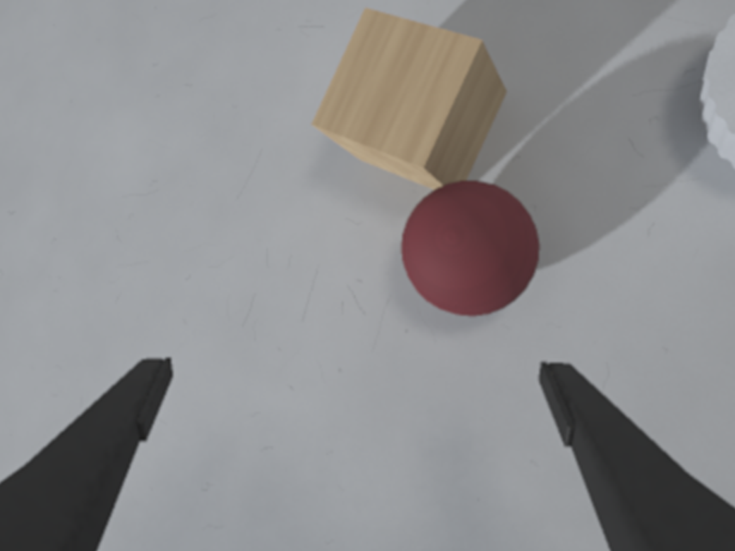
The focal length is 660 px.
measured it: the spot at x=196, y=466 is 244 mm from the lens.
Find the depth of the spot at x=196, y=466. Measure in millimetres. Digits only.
244
